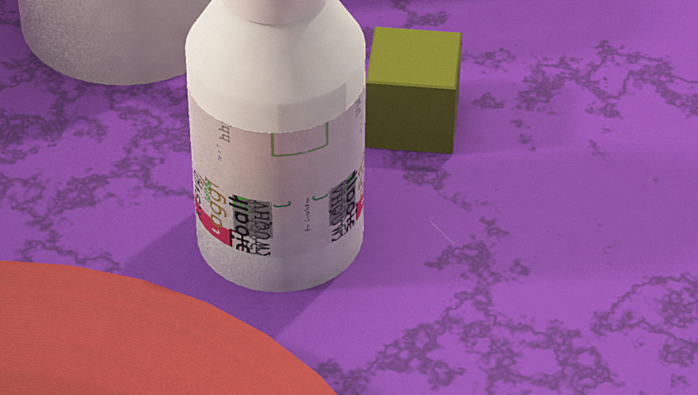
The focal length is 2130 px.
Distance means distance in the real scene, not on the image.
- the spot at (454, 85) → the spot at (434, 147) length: 26 mm.
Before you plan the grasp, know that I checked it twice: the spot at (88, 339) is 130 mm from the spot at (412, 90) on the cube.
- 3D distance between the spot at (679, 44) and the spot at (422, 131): 102 mm.
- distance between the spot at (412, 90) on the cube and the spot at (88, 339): 130 mm.
